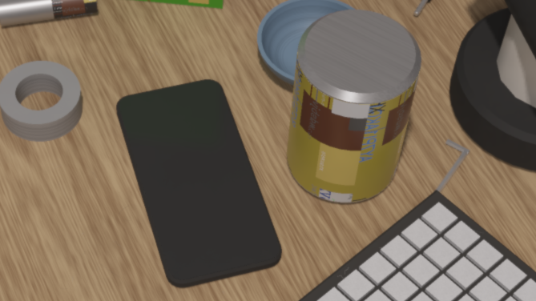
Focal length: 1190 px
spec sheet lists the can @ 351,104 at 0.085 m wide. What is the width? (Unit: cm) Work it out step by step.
Real size = 8.5 cm, as given
There's nothing to calculate: the width is 8.5 cm.
